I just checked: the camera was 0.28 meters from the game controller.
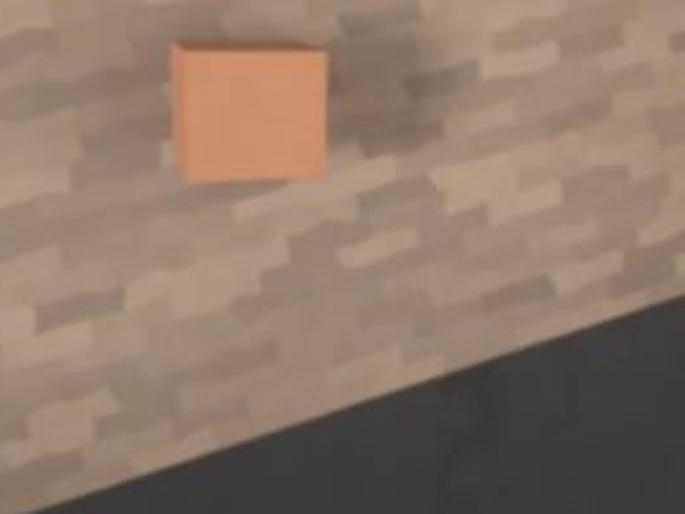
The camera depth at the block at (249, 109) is 0.303 meters.
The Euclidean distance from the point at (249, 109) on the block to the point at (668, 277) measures 0.203 meters.
